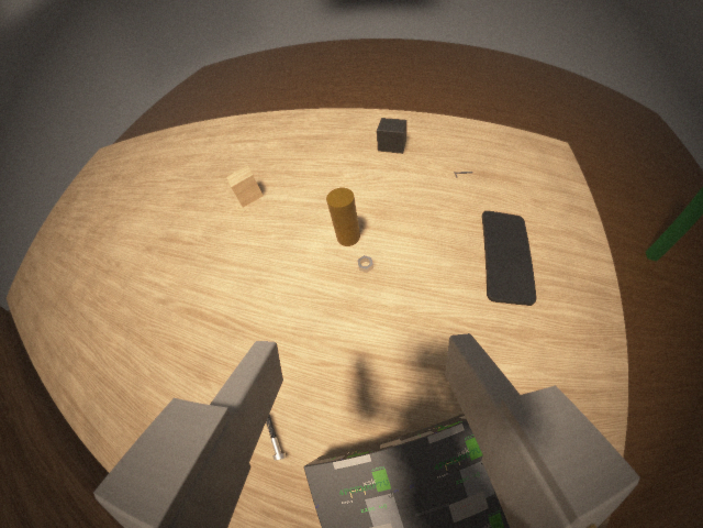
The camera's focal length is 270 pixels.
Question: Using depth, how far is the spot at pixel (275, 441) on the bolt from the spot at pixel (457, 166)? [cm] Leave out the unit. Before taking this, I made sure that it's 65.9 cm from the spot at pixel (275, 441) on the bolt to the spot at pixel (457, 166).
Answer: 65.9

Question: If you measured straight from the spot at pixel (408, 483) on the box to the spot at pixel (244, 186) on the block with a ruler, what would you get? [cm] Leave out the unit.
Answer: 60.4

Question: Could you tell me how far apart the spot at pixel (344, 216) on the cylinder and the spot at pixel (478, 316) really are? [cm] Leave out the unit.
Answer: 27.1

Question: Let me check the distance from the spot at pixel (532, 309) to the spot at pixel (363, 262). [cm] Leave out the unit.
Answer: 31.3

